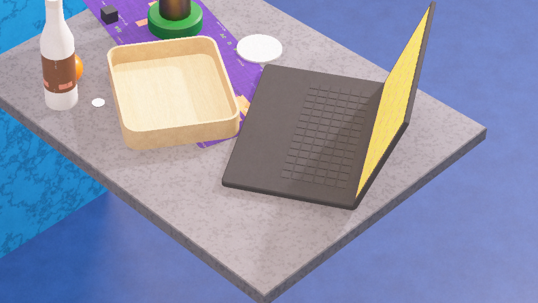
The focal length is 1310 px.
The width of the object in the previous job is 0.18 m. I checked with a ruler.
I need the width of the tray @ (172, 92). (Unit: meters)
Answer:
About 0.22 m
